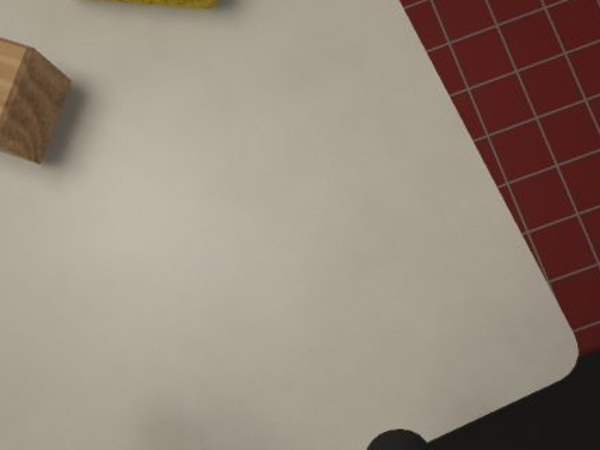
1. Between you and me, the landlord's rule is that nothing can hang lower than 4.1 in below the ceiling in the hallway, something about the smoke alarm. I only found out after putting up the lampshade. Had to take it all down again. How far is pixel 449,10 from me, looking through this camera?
8.9 in.
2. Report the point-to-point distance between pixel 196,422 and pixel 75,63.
5.6 in.
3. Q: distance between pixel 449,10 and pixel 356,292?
4.4 in.
